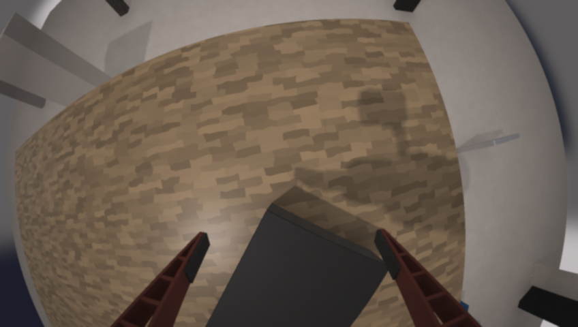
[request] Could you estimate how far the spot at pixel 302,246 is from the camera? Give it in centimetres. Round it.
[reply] 17 cm
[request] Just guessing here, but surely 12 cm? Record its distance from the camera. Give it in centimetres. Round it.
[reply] 17 cm
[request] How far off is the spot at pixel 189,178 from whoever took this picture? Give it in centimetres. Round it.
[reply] 24 cm
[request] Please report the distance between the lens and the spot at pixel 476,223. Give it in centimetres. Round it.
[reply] 104 cm
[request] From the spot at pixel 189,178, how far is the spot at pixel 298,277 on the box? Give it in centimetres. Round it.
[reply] 17 cm
